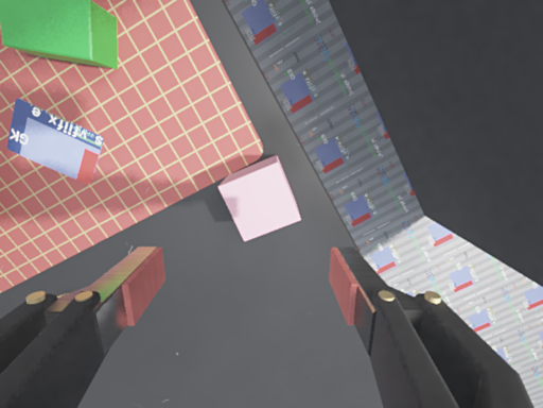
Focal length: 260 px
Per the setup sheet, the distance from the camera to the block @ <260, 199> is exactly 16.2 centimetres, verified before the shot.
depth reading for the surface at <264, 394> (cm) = 26.2
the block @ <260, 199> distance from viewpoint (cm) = 16.2
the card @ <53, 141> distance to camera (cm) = 19
